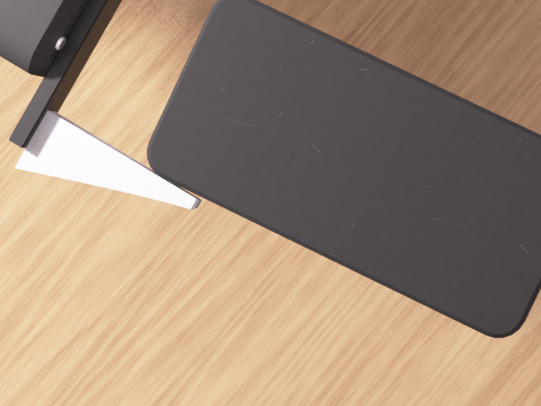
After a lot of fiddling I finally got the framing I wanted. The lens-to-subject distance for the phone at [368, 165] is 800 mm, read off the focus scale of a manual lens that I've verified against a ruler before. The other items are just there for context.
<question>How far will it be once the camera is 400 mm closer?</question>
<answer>That would be 400 mm.</answer>
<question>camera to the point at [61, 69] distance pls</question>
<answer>The range from the camera to the point at [61, 69] is 810 mm.</answer>
